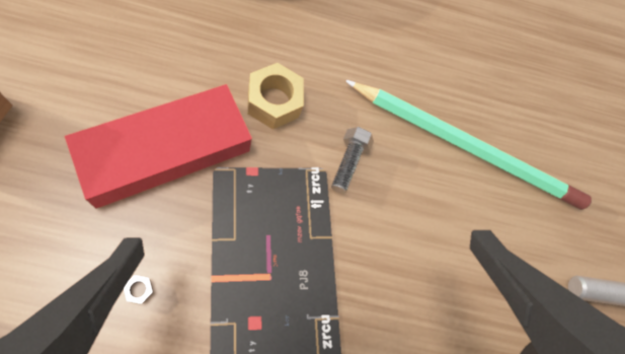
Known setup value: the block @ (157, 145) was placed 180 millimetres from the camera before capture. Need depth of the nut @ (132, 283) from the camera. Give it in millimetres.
172
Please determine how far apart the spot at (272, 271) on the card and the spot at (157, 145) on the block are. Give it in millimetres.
74
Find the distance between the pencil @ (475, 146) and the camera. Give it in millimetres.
222
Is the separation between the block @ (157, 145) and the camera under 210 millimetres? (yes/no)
Yes.
